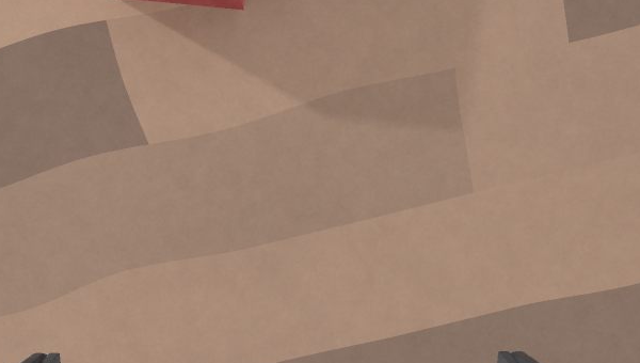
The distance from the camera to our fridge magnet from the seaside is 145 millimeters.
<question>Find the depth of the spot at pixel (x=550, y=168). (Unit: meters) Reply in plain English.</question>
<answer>Looks like 0.139 metres.</answer>
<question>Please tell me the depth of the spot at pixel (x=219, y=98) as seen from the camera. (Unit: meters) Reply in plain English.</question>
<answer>Looks like 0.13 metres.</answer>
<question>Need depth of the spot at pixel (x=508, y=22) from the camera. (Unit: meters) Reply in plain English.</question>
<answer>0.133 metres or so.</answer>
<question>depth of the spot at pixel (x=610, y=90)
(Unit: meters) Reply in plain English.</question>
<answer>About 0.138 metres from the camera.</answer>
